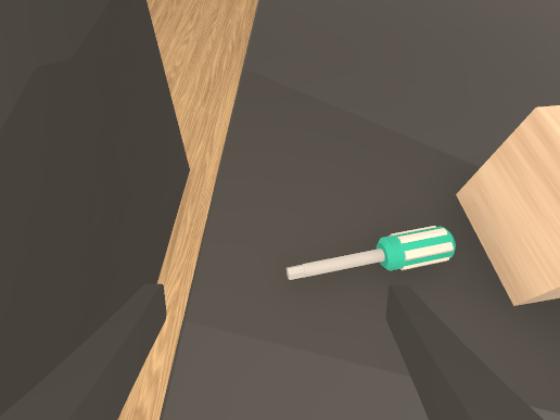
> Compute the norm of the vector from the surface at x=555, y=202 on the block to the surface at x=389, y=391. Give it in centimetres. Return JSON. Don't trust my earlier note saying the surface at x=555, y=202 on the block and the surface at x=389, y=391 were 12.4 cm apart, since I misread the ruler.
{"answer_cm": 13.4}
